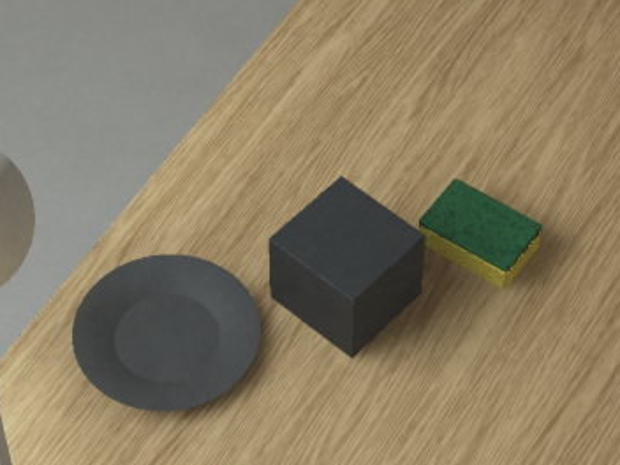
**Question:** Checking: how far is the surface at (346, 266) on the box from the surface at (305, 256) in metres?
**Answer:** 0.03 m

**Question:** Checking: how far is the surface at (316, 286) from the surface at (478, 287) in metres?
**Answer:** 0.16 m

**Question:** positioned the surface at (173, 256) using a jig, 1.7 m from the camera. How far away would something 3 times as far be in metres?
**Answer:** 5.1 m

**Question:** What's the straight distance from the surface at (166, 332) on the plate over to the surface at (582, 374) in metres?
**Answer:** 0.35 m

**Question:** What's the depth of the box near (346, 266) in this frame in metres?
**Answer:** 1.61 m

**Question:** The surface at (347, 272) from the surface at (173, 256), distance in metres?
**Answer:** 0.18 m

